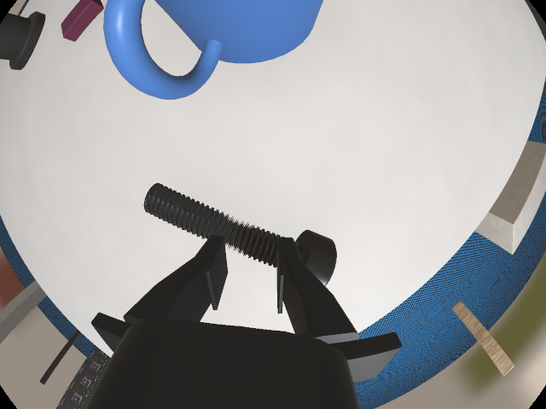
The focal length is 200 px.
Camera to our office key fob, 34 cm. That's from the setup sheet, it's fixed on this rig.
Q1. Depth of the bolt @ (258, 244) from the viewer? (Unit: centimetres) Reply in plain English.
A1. In camera coordinates, the bolt @ (258, 244) has a depth of 11 cm.

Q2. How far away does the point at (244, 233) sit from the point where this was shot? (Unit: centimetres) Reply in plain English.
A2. The distance between the lens and the point at (244, 233) is 11 cm.

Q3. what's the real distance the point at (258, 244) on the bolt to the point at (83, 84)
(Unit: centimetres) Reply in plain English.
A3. Between the point at (258, 244) on the bolt and the point at (83, 84), the distance is 20 cm.

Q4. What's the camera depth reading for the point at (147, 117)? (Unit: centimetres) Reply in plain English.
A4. The camera sees the point at (147, 117) at a depth of 11 cm.

